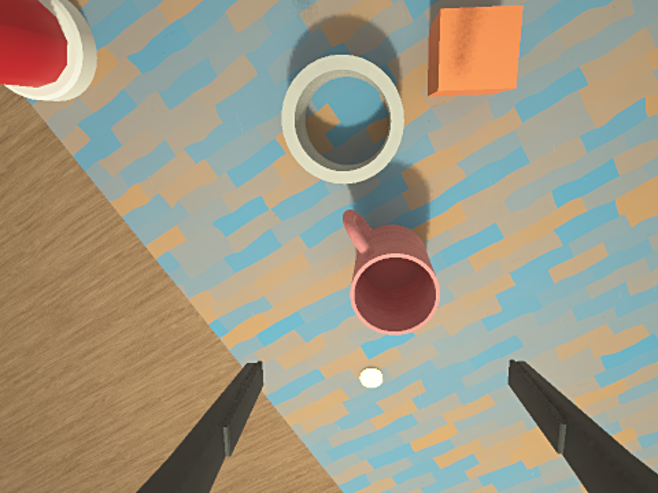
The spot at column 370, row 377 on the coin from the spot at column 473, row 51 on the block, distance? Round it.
33 centimetres

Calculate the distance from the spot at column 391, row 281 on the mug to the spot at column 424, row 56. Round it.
21 centimetres

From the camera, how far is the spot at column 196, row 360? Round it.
155 centimetres

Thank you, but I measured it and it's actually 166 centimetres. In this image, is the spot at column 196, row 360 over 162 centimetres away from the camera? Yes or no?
Yes

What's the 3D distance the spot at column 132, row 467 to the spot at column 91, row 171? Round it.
197 centimetres

